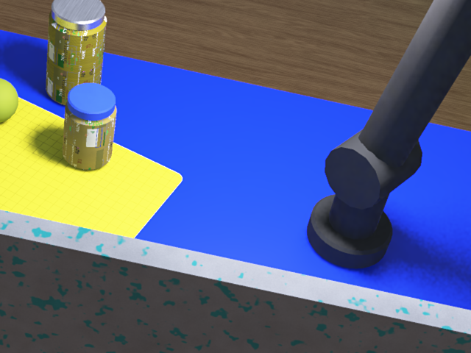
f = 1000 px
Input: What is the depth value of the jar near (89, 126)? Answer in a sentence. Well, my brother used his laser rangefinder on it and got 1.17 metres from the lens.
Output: The camera is separated from the jar near (89, 126) by 1.17 metres.
